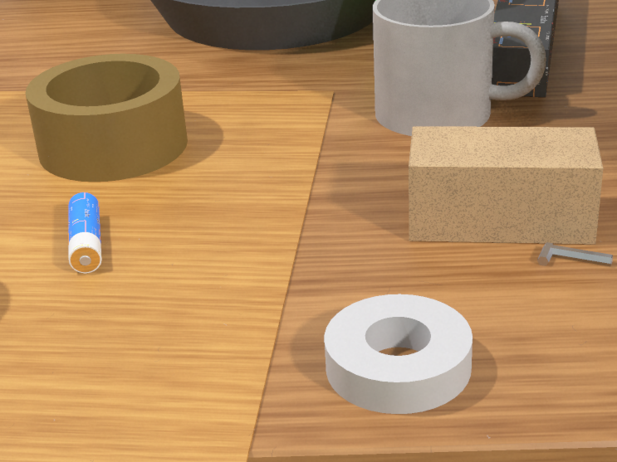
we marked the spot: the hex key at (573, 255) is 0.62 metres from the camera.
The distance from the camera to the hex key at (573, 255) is 0.62 metres.
